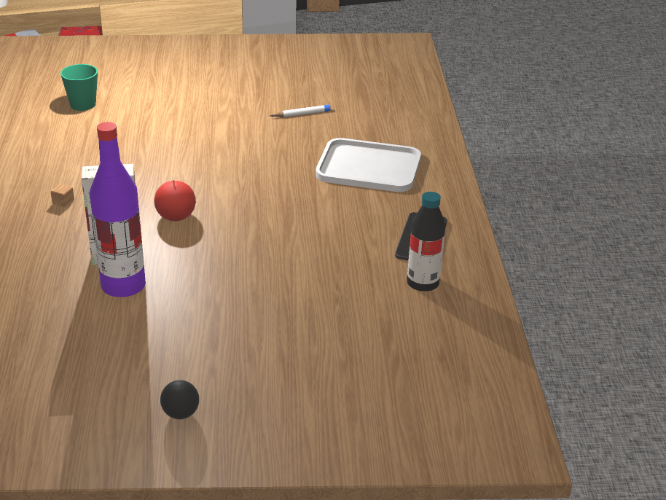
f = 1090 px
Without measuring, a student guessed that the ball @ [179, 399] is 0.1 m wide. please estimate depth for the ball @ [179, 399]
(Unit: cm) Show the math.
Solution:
True size: about 5.5 cm
Endpoints: (166, 413), (193, 386)
Size in the image = sqrt((193 - 166)^2 + (413 - 386)^2) = 38 px
Depth = focal length * true size / size in the image = 1090 * 5.5 / 38 = 157.8 cm
